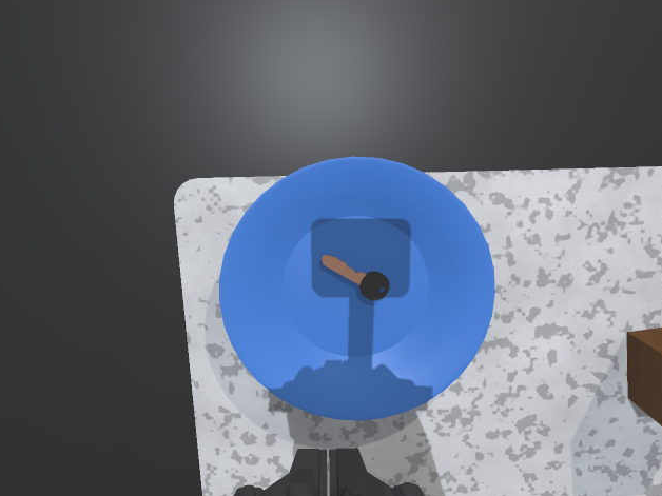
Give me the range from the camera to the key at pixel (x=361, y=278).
Roughly 29.5 cm.
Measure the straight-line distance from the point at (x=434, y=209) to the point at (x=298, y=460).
Roughly 17.7 cm.
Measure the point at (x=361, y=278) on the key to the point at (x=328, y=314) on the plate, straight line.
Roughly 3.4 cm.
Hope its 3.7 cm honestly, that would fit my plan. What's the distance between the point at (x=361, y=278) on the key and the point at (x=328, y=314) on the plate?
Roughly 3.4 cm.
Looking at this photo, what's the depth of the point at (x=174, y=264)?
Roughly 30.2 cm.
